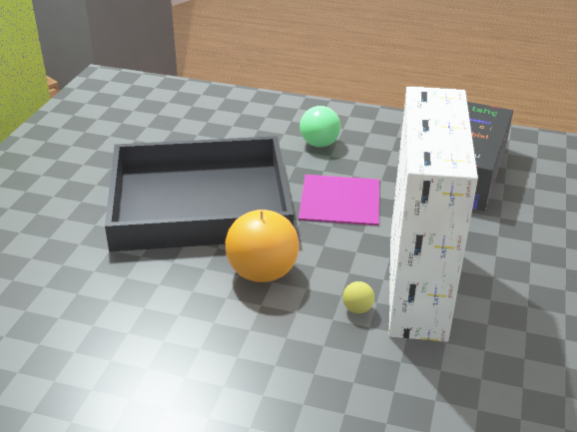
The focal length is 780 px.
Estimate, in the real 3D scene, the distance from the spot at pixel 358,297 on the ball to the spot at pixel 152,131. Approx. 18.5 in.
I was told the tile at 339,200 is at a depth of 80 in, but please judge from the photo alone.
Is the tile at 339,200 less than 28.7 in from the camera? No.
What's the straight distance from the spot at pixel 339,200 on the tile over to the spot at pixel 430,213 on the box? Approx. 11.6 in.
